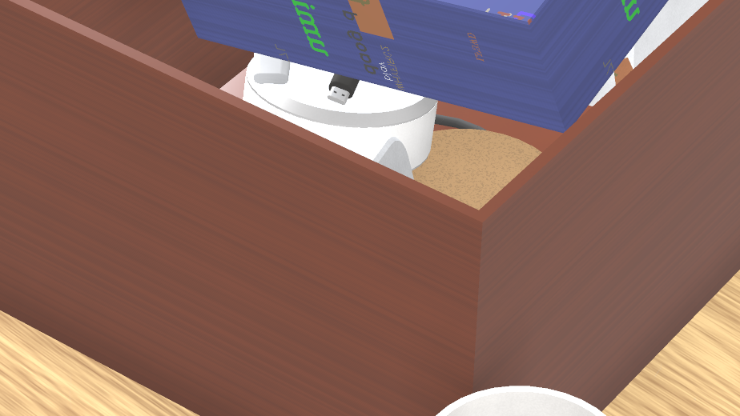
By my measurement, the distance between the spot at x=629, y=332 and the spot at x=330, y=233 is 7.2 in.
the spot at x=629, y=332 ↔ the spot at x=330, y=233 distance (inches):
7.2
